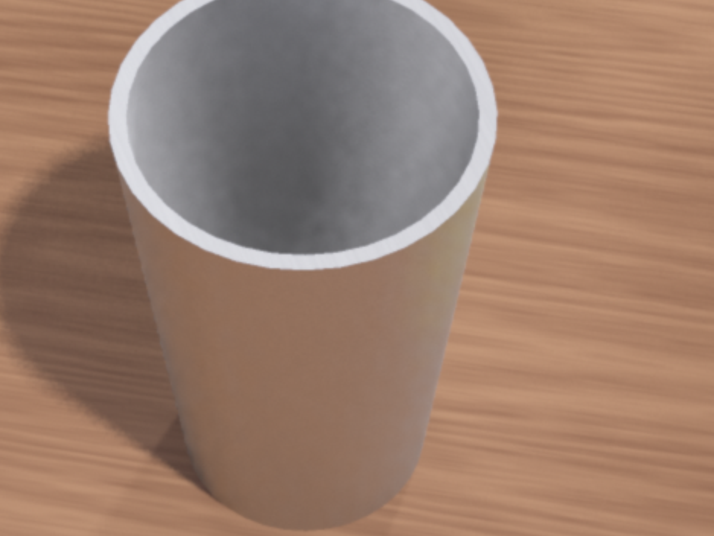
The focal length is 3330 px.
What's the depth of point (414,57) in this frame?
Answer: Roughly 59.6 centimetres
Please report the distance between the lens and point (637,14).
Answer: Roughly 71.9 centimetres
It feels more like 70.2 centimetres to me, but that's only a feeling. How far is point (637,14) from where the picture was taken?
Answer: Roughly 71.9 centimetres
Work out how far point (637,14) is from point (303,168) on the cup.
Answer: Roughly 12 centimetres
